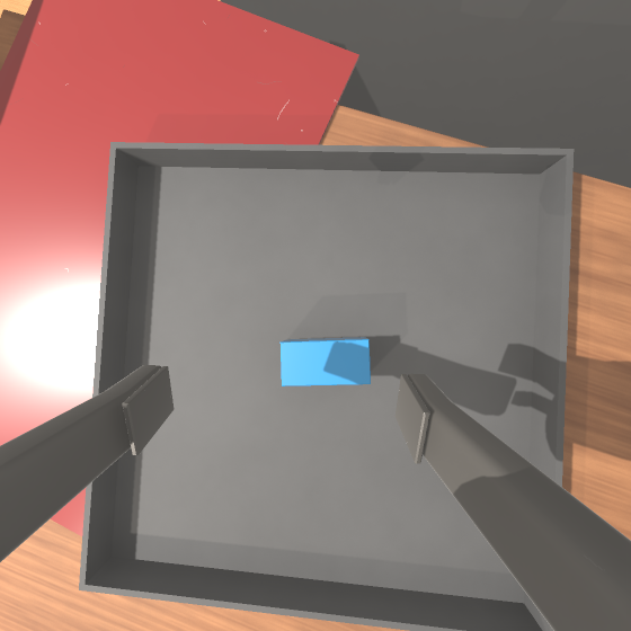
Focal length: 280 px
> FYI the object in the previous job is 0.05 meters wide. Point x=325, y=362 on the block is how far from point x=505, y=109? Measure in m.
The distance is about 0.626 meters.
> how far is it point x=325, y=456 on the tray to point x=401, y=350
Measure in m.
Estimated: 0.098 meters.
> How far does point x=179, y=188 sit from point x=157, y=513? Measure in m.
My estimate is 0.254 meters.
